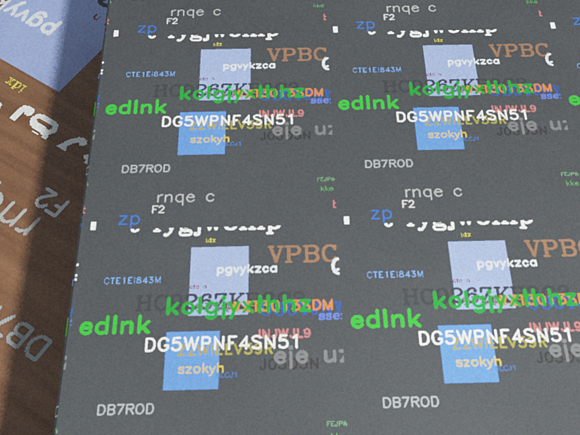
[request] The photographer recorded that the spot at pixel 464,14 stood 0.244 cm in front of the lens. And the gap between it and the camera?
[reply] About 0.244 m, going by the photo. Is 0.244 cm a typo?
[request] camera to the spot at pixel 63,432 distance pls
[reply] 0.183 m
